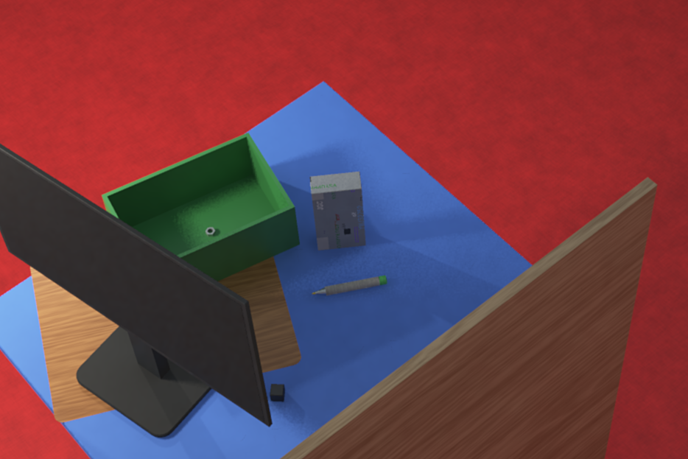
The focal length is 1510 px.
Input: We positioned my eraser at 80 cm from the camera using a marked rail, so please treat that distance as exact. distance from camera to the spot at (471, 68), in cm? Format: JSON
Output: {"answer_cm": 412}
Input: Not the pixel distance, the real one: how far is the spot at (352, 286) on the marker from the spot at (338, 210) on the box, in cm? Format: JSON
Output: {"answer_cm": 14}
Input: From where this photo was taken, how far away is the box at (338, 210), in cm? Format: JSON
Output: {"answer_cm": 272}
